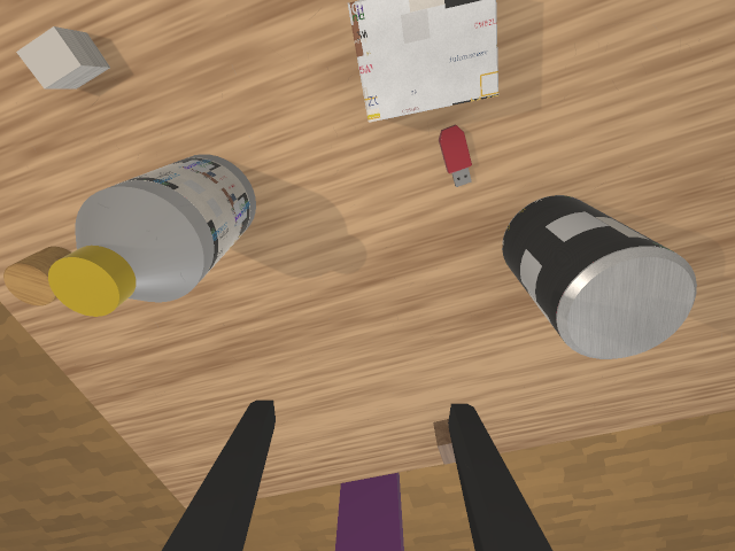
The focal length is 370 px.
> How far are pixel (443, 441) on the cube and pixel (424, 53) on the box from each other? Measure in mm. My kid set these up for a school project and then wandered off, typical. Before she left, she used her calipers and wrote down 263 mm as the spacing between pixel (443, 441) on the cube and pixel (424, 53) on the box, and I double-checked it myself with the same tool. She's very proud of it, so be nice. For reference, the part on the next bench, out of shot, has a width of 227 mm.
263 mm
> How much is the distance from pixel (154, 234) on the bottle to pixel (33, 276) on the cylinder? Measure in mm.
about 142 mm
